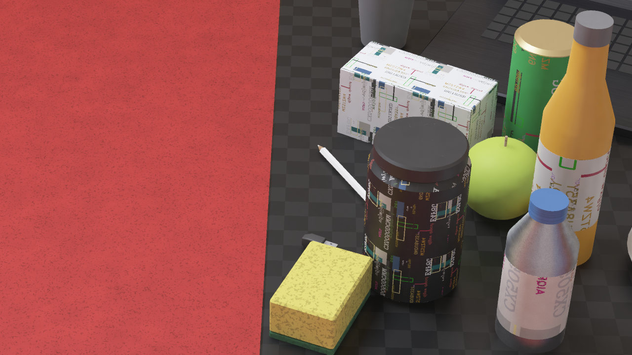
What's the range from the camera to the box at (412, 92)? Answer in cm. around 136.4 cm
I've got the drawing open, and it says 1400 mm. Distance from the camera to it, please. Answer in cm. 140 cm
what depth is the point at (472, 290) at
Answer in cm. around 128.1 cm
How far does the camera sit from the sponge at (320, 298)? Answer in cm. around 120.3 cm
